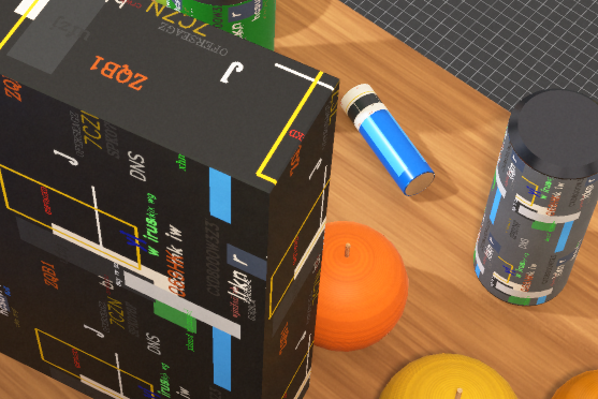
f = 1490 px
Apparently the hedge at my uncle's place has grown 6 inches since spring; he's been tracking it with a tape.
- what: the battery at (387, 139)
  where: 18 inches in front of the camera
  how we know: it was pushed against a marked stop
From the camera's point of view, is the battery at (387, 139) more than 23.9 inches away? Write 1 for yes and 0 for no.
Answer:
0
